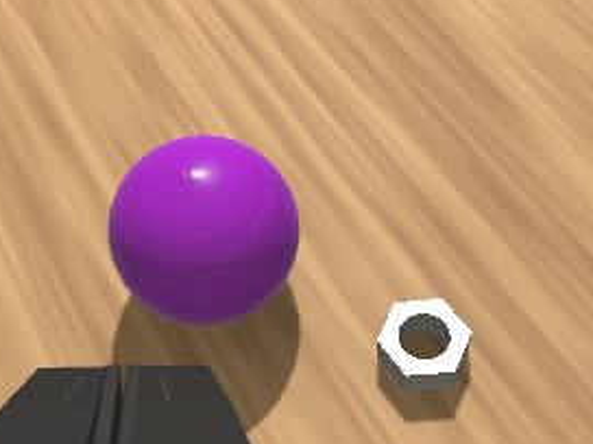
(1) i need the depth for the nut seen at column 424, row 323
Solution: 19.6 centimeters
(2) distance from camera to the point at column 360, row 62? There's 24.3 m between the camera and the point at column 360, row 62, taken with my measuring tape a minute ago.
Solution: It looks closer to 24.3 centimeters, so I'd double-check that 24.3 m.
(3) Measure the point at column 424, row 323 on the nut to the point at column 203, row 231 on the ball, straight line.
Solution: 5.2 centimeters
